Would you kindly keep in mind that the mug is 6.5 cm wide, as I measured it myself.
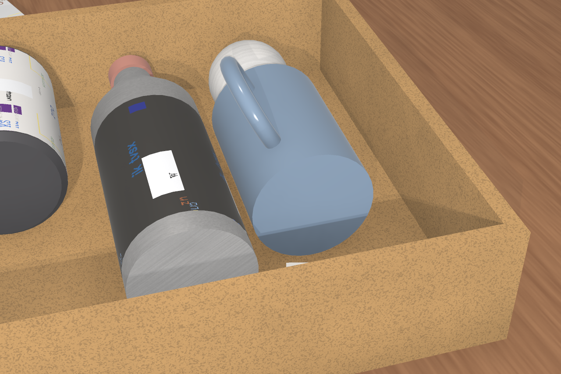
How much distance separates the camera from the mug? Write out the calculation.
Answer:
Actual size = 6.5 cm (your figure)
Edges: (230, 172), (339, 127)
Apparent size = √((339 − 230)² + (172 − 127)²) = 118 px
Focal length ≈ 890 px
Depth = focal length × actual size ÷ apparent size = 890 × 6.5 ÷ 118 = 49.0 cm
